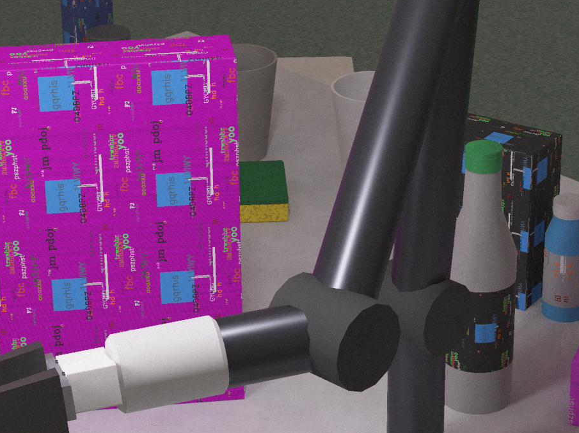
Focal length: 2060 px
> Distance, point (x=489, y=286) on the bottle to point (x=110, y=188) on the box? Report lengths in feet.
About 1 foot
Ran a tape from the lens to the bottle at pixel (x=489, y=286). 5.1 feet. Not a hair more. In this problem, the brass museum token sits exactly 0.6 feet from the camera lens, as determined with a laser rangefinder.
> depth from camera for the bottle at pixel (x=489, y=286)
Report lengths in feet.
5.1 feet
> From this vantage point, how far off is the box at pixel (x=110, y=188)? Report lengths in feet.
About 5 feet
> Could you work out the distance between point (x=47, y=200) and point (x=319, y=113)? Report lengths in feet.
About 2.2 feet
